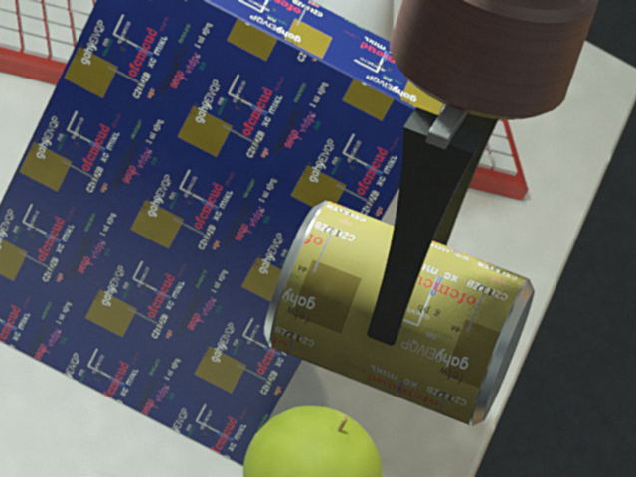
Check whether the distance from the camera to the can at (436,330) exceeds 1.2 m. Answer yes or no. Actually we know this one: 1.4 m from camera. Yes
